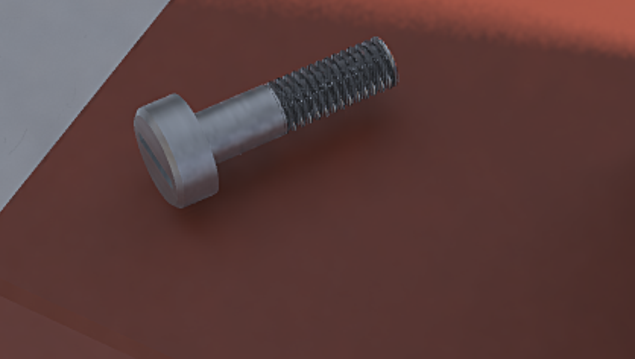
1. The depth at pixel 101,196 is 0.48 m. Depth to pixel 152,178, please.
~0.48 m
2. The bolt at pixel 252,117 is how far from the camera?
~0.47 m
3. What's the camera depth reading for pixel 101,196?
0.48 m
